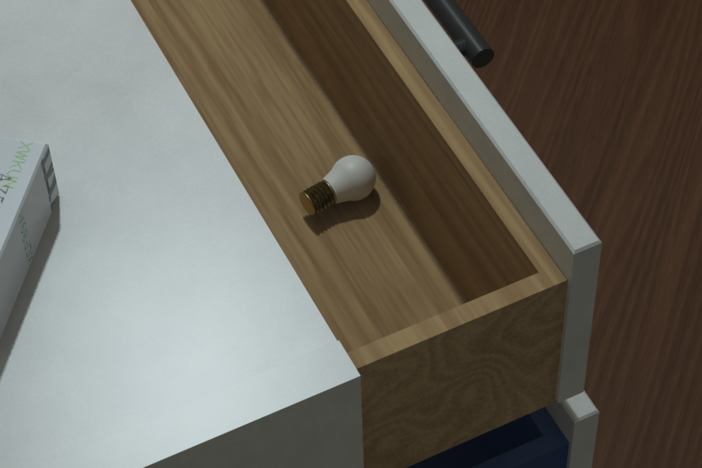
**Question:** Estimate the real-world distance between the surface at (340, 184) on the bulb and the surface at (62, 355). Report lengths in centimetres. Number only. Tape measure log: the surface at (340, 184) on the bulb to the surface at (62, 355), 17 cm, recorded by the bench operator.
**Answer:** 17

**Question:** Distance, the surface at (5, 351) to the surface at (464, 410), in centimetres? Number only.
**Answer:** 15.5

